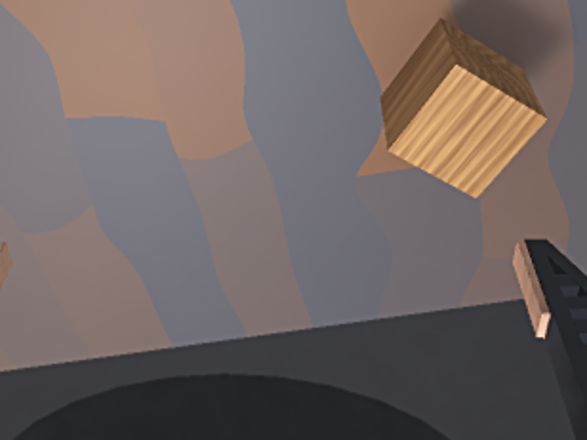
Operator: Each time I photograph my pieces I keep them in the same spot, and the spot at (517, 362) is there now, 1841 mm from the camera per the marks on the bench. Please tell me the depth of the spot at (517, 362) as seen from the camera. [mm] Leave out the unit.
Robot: 1841
